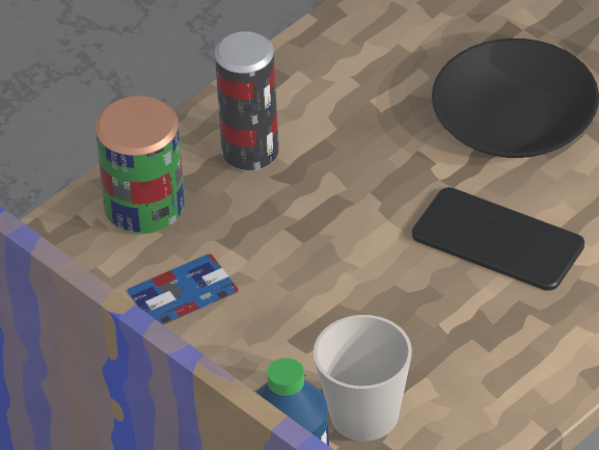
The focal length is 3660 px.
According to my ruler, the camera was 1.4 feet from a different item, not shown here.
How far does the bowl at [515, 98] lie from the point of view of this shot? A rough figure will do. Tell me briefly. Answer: 11 feet, roughly.
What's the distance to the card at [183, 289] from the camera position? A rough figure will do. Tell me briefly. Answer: Estimated at 11 feet.
